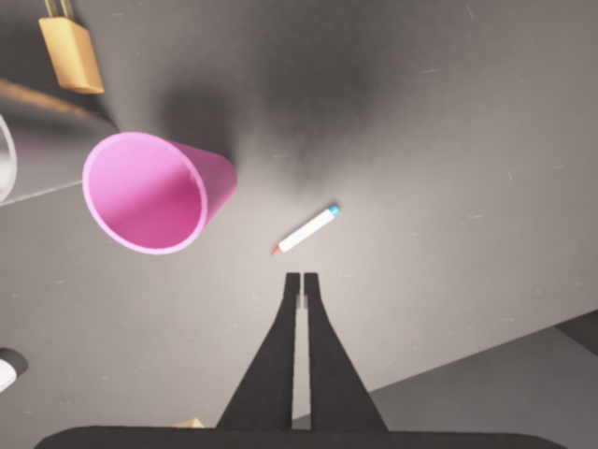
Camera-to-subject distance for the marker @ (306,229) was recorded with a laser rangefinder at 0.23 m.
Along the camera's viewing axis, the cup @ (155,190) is 0.18 m out.
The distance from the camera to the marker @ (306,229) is 0.23 m.
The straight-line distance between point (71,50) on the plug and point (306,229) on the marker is 0.24 m.
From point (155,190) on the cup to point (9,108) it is 0.08 m.
